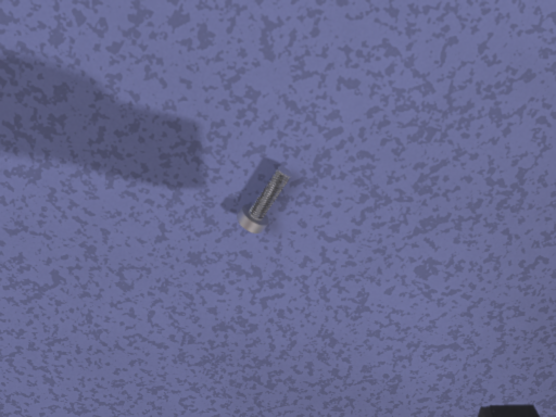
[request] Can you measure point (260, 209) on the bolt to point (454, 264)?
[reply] 2.8 inches
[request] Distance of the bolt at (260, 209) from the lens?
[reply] 6.6 inches
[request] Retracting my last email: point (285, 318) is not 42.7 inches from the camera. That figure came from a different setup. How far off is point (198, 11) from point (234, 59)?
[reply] 0.6 inches
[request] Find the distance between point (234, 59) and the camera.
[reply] 5.9 inches
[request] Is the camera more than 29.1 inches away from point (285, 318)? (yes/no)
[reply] No
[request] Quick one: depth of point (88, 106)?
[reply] 6.2 inches
